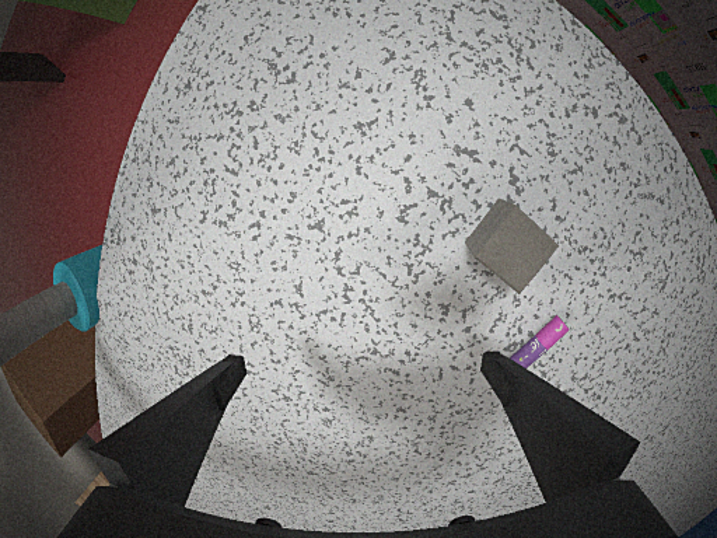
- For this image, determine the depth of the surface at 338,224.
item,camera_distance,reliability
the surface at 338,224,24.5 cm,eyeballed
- Around 18.1 cm.
